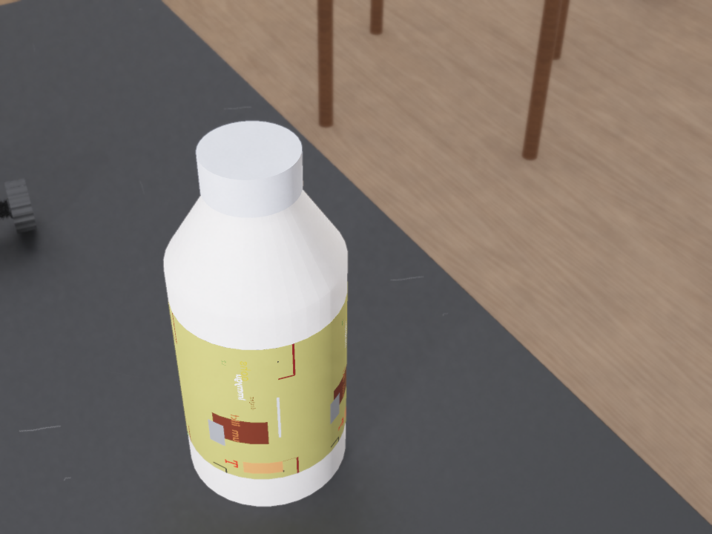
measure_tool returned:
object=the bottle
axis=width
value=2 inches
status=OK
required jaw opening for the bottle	2 inches
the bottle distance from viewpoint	11 inches
